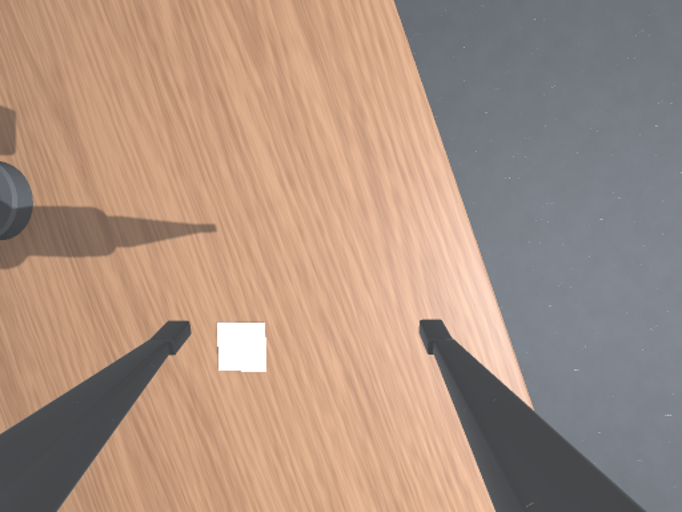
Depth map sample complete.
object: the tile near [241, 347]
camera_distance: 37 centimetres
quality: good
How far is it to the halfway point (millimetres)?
It works out to 185 millimetres.
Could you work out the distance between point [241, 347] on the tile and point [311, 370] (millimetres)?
77 millimetres
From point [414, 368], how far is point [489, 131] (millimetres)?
I get 791 millimetres.
